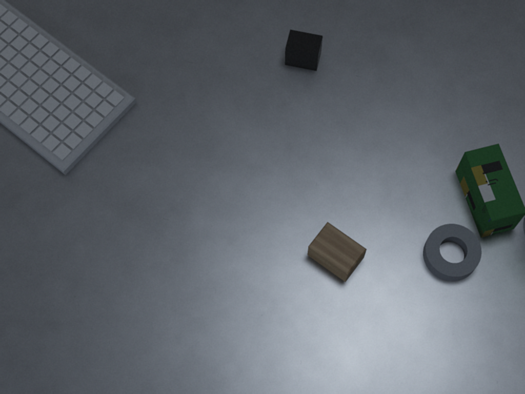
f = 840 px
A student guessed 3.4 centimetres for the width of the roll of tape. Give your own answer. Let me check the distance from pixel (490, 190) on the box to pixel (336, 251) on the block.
18.9 centimetres

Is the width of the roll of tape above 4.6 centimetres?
yes

